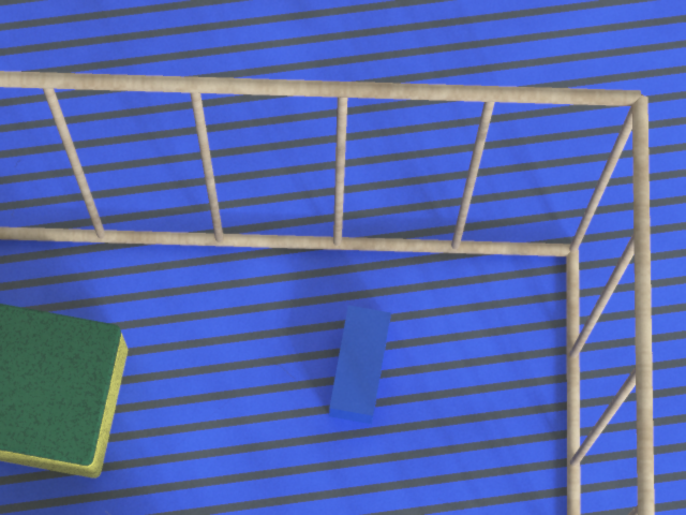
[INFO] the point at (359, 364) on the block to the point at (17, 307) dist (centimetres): 14.1
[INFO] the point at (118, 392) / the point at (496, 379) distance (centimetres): 15.8
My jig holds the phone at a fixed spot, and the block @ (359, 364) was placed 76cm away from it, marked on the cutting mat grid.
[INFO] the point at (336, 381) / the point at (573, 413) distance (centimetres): 9.3
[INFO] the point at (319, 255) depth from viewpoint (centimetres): 78.9
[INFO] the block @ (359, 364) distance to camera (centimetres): 76
